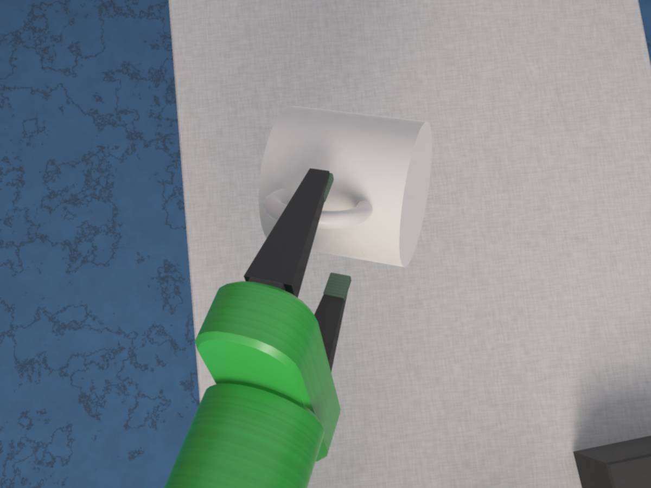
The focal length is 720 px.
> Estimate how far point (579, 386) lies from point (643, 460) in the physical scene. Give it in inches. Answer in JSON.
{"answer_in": 4.4}
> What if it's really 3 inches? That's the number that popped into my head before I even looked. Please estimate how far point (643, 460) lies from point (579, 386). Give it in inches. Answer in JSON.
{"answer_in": 4.4}
